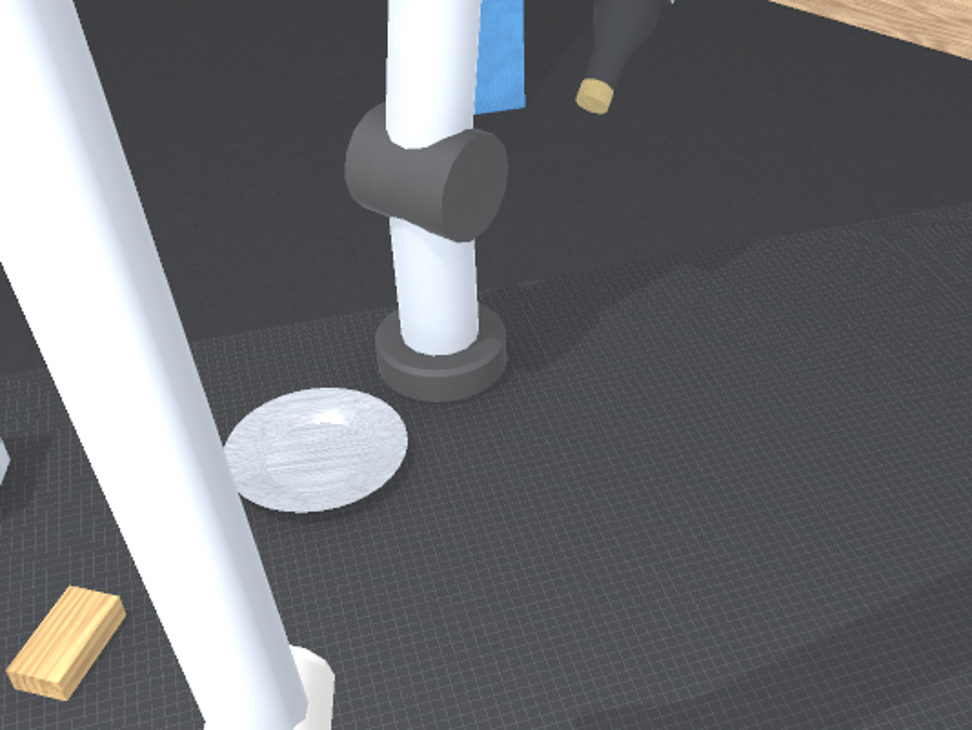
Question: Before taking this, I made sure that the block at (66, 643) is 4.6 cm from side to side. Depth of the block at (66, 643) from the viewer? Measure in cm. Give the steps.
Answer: Physical size: about 4.6 cm (as stated)
Edges: (41, 625), (94, 661)
Size in the image = sqrt((94 - 41)^2 + (661 - 625)^2) = 64 px
Focal length: about 1160 px
Depth = focal length * physical size / size in the image = 1160 * 4.6 / 64 = 83.4 cm
